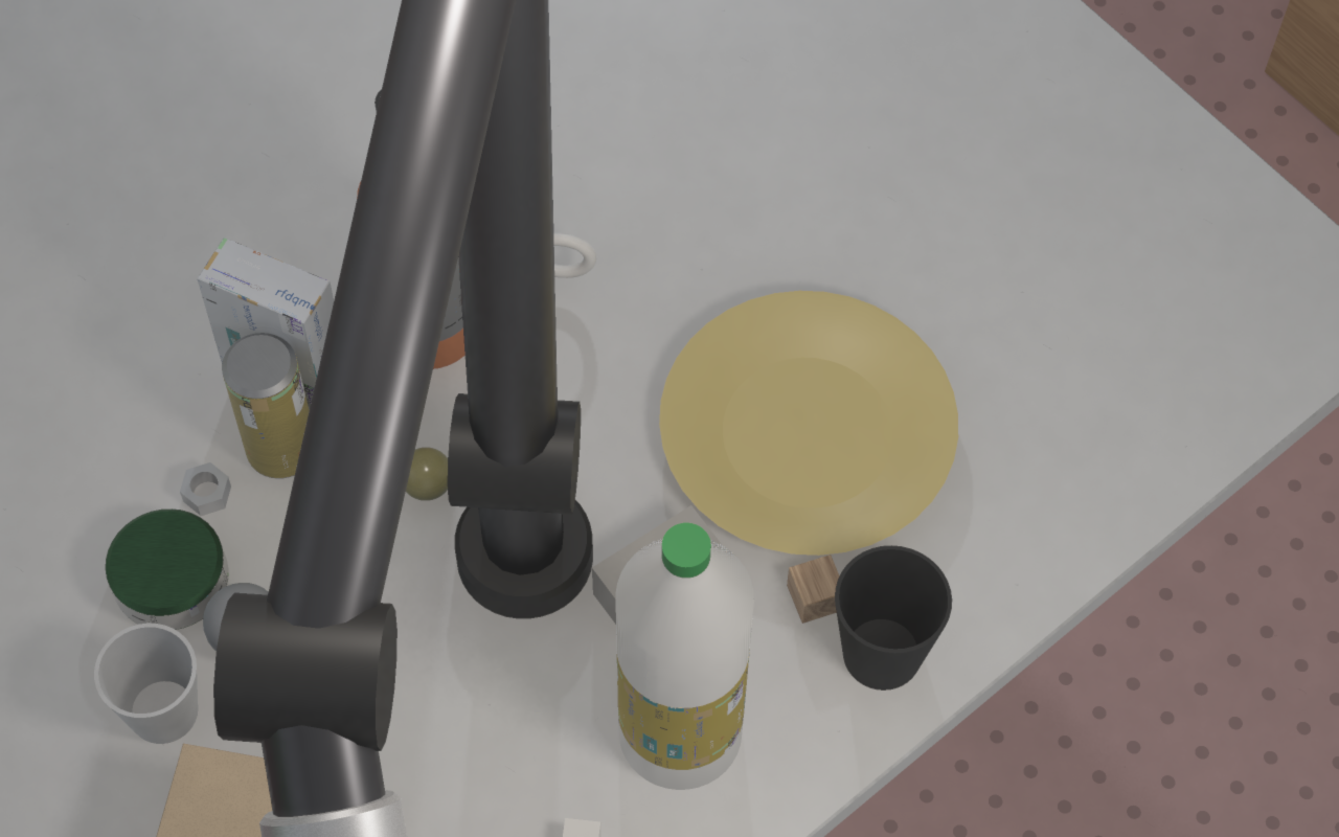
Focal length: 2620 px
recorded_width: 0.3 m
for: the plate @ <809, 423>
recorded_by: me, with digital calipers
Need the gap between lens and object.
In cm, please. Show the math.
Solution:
Physical size ≈ 30.0 cm (your figure)
Endpoints: (659, 423), (957, 423)
Size in pixels = 957 - 659 = 298 px
Distance from the camera = focal length * physical size / size in pixels = 2620 * 30.0 / 298 = 263.8 cm
